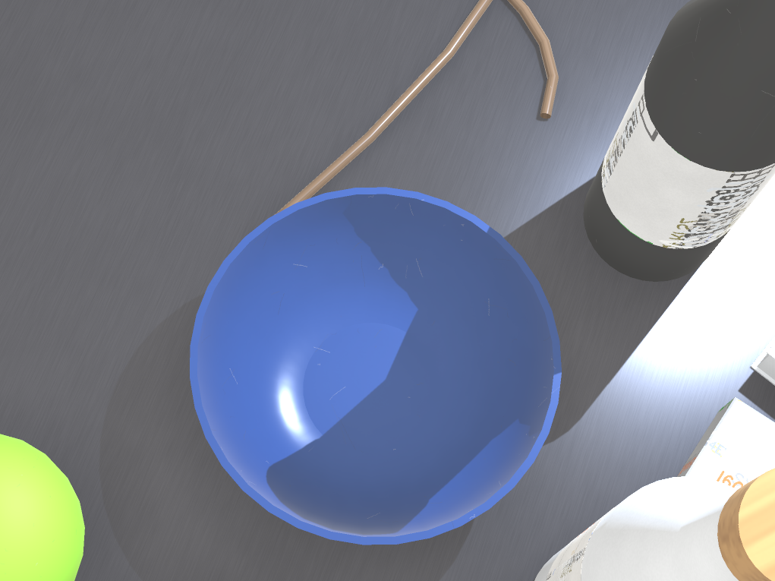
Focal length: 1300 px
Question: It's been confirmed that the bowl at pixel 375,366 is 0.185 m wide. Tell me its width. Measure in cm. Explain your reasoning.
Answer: True span = 18.5 cm (from the question)
There's nothing to calculate: the width is 18.5 cm.
